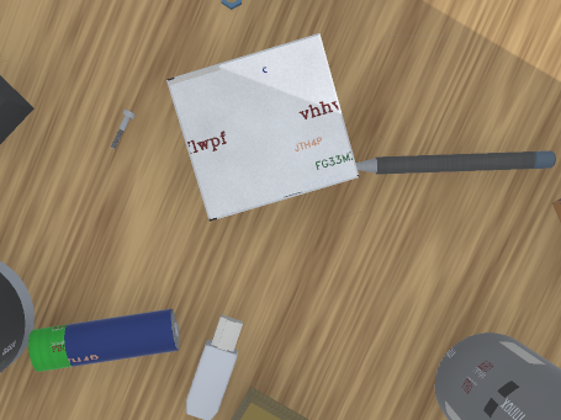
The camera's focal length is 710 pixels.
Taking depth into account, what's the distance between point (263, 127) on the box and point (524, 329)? 182 mm.
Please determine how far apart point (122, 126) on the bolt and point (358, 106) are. 115 mm.
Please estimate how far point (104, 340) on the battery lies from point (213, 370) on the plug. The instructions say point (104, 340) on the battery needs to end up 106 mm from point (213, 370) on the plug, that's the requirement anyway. 55 mm.
